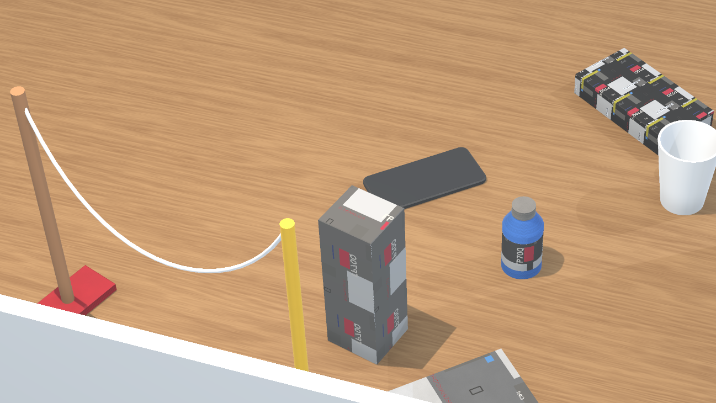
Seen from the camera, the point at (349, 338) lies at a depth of 1.96 meters.
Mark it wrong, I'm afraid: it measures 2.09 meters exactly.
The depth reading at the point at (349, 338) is 2.09 meters.
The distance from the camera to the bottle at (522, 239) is 2.14 meters.
